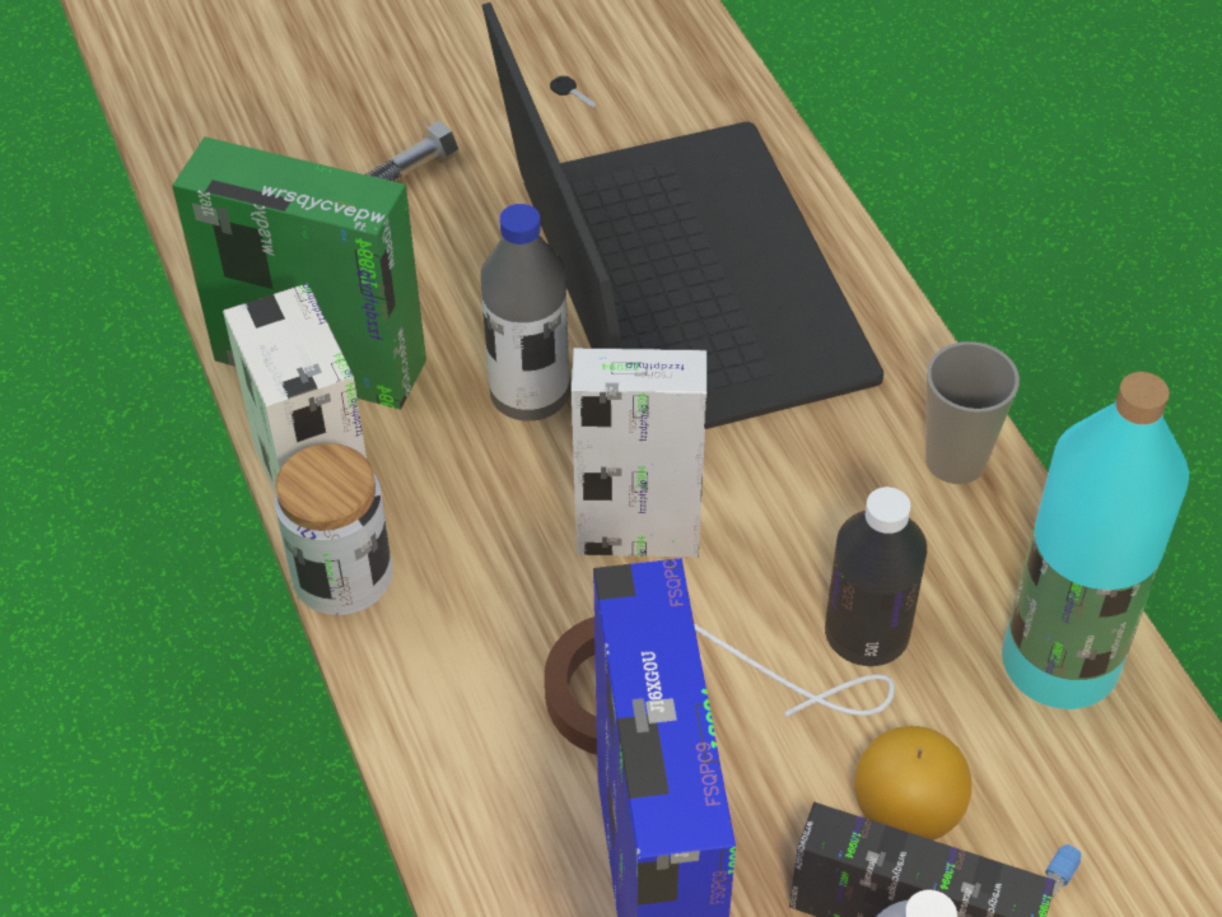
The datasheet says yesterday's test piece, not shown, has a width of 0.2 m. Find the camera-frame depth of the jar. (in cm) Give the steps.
True size ≈ 7.5 cm
Edge pixels: (281, 537), (384, 520)
Size in pixels = √((384 − 281)² + (537 − 520)²) = 104 px
Focal length ≈ 2050 px
Depth = focal length × true size / size in pixels = 2050 × 7.5 / 104 = 147.8 cm
